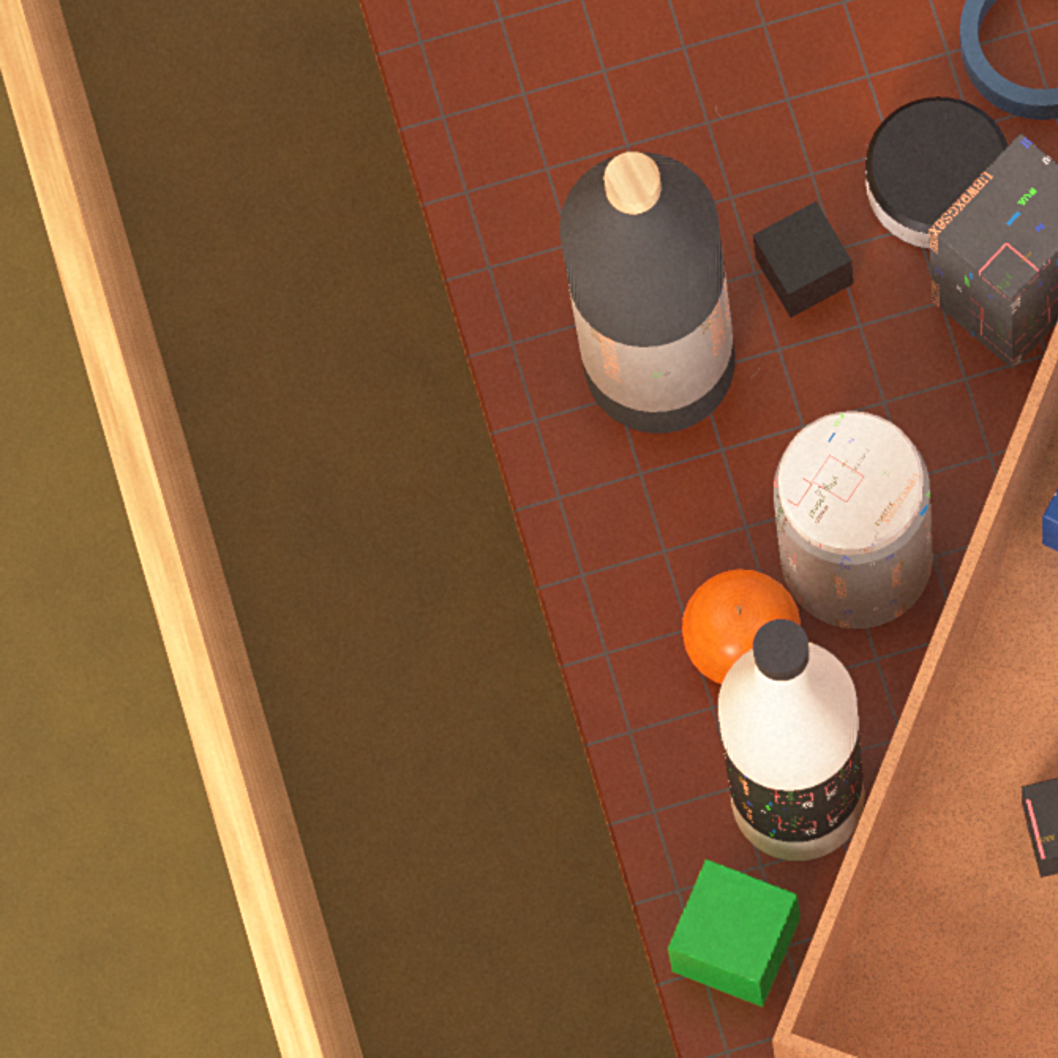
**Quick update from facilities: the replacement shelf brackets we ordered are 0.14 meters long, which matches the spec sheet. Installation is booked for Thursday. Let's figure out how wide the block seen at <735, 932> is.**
0.06 meters, roughly.

